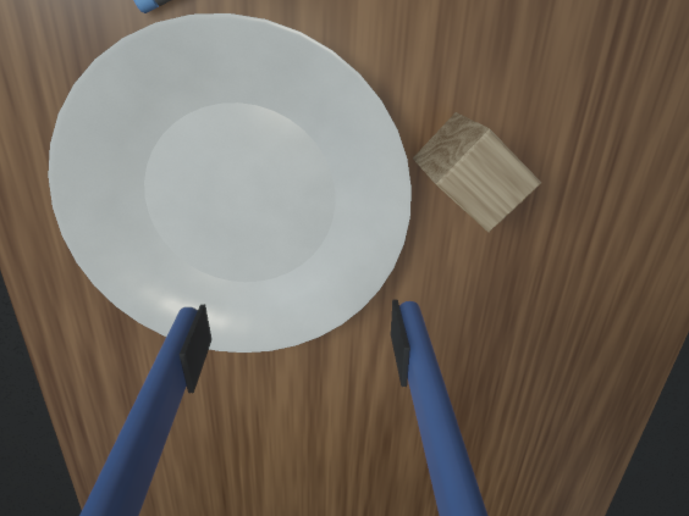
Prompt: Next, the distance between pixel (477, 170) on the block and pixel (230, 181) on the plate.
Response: 14.7 cm

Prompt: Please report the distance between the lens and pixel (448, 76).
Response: 25.9 cm

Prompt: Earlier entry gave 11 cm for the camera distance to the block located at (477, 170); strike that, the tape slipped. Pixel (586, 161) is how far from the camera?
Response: 29 cm

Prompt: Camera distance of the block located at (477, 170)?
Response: 22.6 cm

